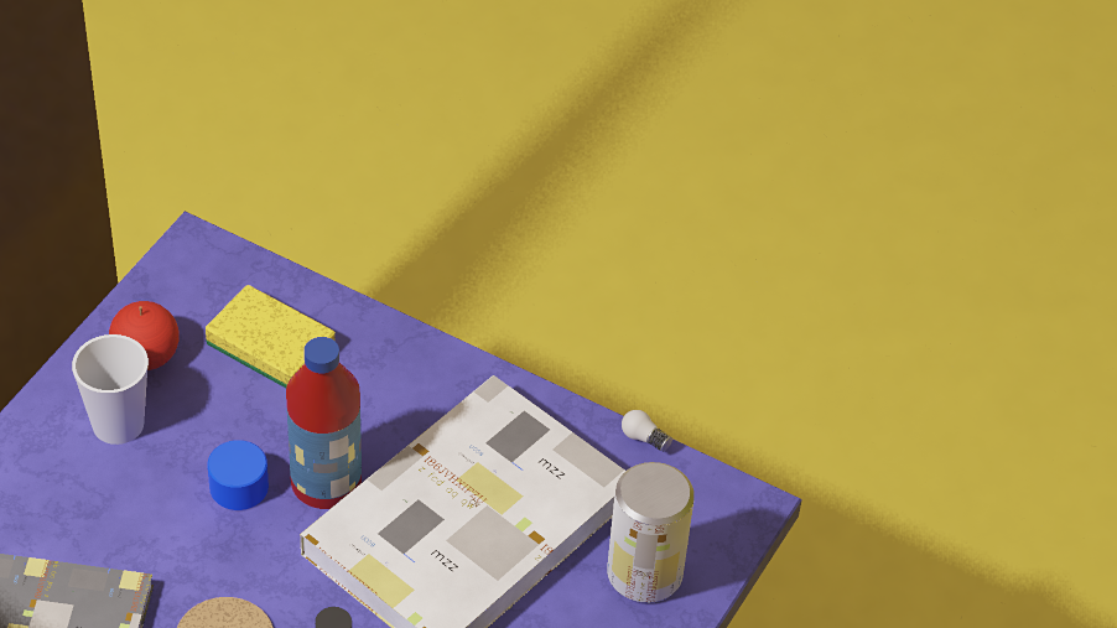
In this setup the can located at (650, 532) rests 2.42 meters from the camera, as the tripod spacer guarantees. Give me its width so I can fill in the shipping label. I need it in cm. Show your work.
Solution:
Depth ≈ 242.0 cm (given)
Endpoints: (612, 527), (687, 537)
Size in pixels = √((687 - 612)² + (537 - 527)²) = 76 px
Focal length ≈ 2580 px
Physical size = depth · size in pixels / focal length = 242.0 · 76 / 2580 = 7.1 cm
